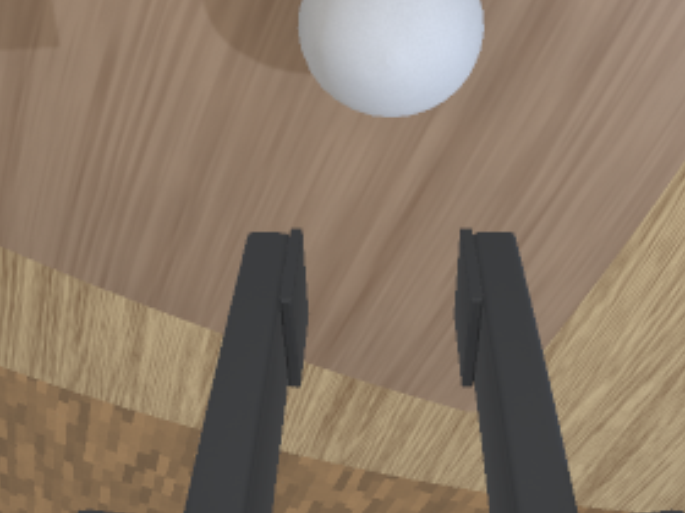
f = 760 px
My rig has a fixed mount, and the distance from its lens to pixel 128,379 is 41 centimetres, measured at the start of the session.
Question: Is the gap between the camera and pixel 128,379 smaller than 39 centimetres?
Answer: Nope.

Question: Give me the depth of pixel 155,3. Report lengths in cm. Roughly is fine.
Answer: The camera is 27 centimetres from pixel 155,3.

